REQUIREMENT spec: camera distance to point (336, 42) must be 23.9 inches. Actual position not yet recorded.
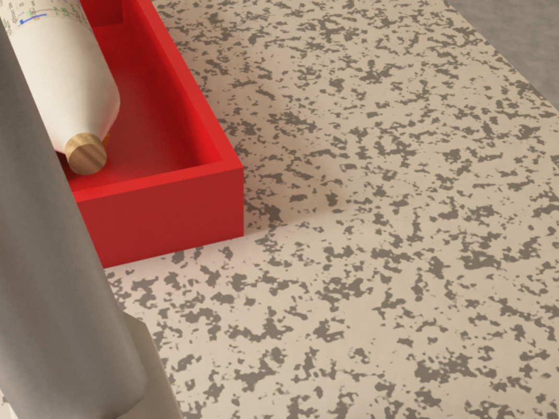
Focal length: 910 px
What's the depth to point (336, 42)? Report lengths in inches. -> 40.6 inches
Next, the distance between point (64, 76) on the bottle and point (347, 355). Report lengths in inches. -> 12.5 inches
